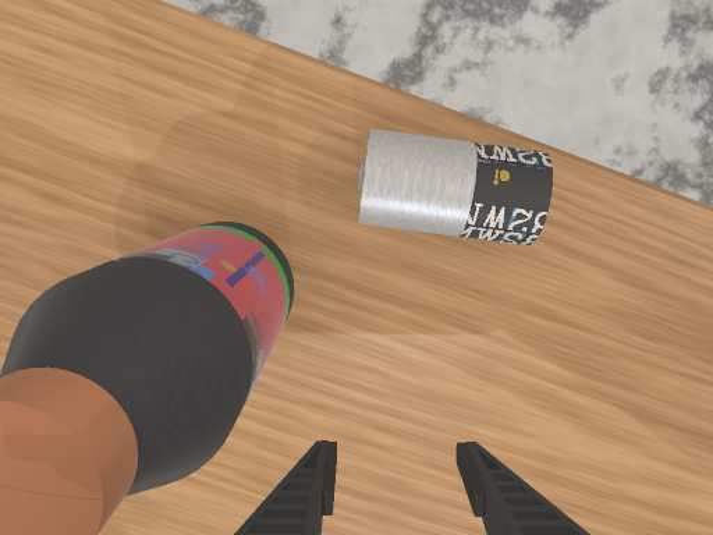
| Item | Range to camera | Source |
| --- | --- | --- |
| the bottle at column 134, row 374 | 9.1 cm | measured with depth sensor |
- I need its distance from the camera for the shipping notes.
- 9.1 cm
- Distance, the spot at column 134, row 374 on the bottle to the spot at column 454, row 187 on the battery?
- roughly 10.3 cm
